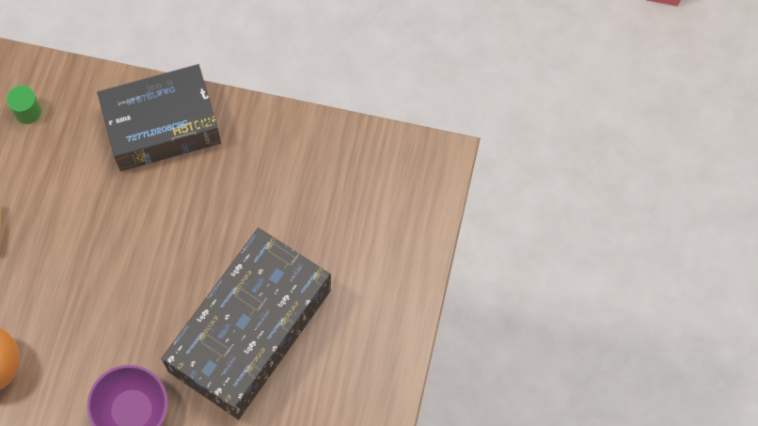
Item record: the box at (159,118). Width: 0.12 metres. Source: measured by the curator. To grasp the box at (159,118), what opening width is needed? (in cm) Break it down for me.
Real size ≈ 12.0 cm (as stated)
There's nothing to calculate: the width is 12.0 cm.
